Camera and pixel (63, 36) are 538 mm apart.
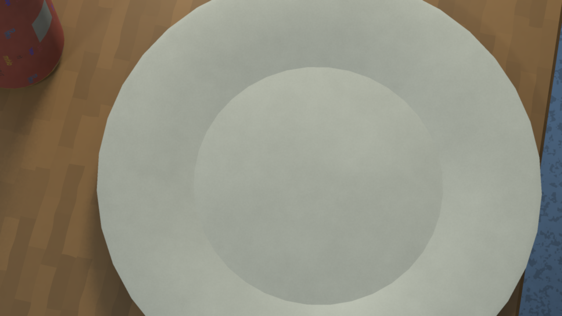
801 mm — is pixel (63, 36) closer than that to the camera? Yes.
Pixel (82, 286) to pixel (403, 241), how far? 138 mm.
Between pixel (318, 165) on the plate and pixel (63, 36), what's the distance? 129 mm.
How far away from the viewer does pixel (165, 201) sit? 513 mm.
